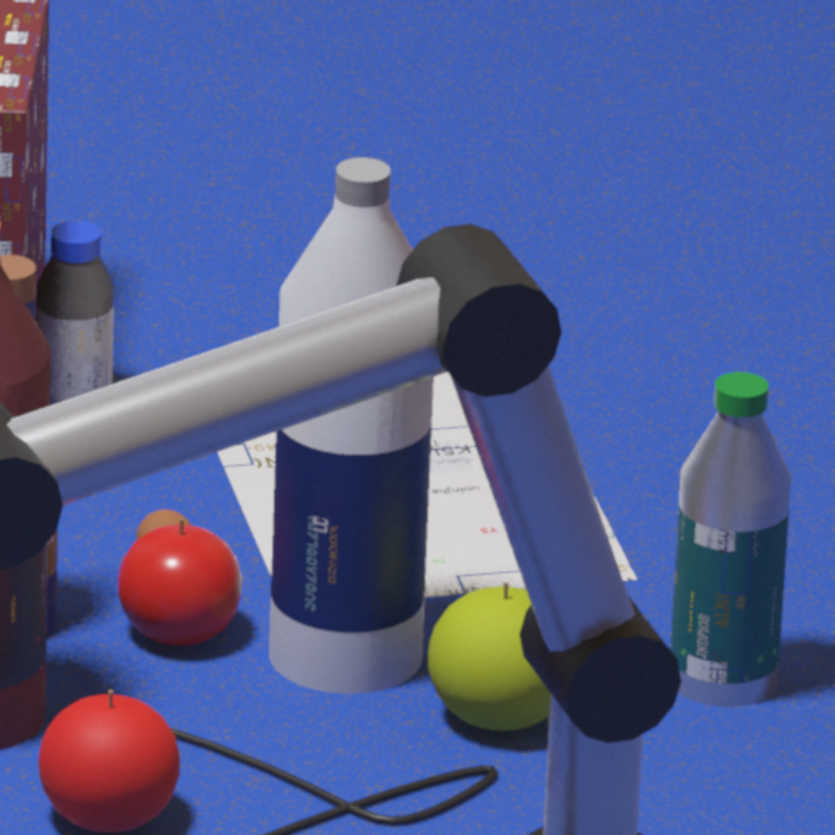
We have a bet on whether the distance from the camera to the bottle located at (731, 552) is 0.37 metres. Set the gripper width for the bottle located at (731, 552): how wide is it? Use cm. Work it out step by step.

Depth ≈ 451.4 cm
Edges: (678, 535), (786, 542)
Size in pixels = √((786 - 678)² + (542 - 535)²) = 108 px
Focal length ≈ 8010 px
Real size = depth × size in pixels / focal length = 451.4 × 108 / 8010 = 6.1 cm
